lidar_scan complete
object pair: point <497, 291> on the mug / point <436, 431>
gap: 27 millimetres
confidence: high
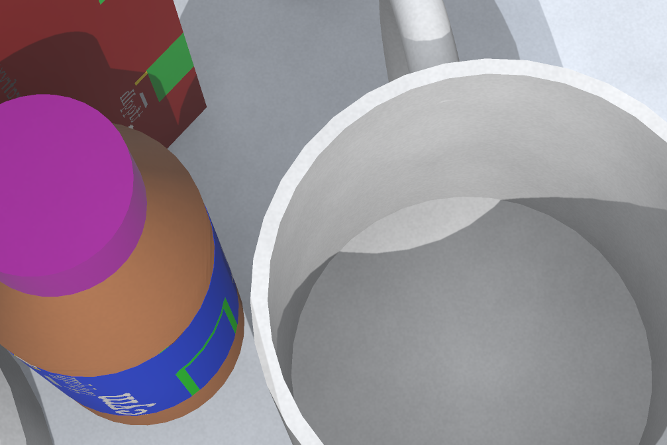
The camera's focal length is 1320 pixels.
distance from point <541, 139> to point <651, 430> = 52 millimetres.
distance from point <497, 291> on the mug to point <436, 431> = 27 millimetres.
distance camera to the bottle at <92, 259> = 157 millimetres.
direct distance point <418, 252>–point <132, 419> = 57 millimetres.
